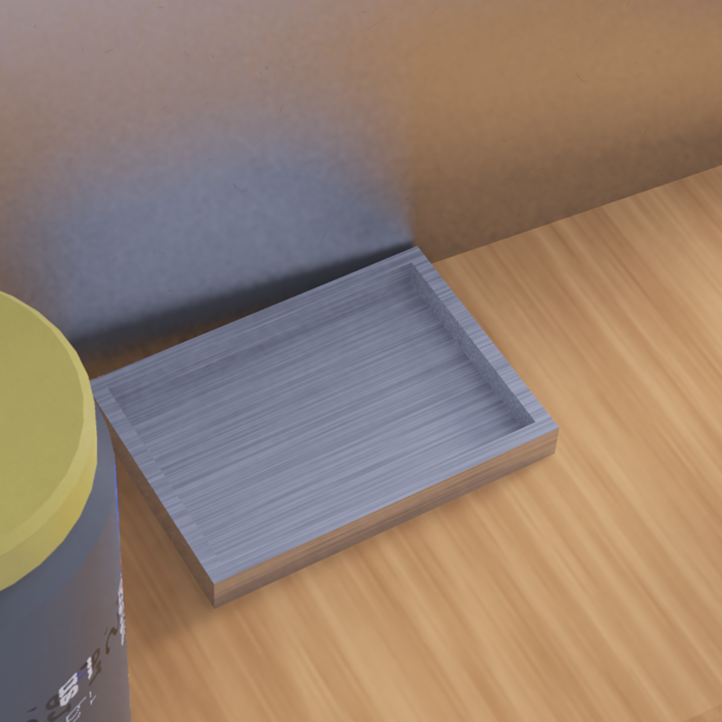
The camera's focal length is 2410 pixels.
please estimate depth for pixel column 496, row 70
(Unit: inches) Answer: 24 inches
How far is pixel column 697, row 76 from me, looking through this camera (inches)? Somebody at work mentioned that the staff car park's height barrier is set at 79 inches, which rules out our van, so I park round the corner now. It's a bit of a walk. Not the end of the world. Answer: 26 inches
